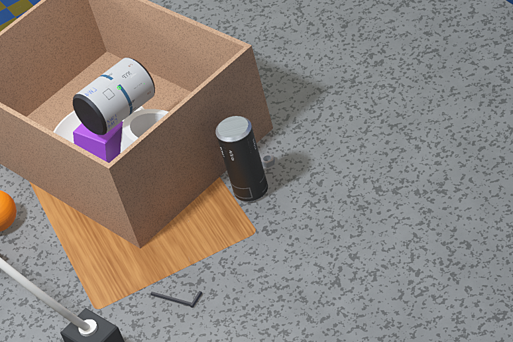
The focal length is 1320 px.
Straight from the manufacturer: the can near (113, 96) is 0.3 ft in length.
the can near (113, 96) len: 0.3 ft
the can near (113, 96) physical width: 0.2 ft
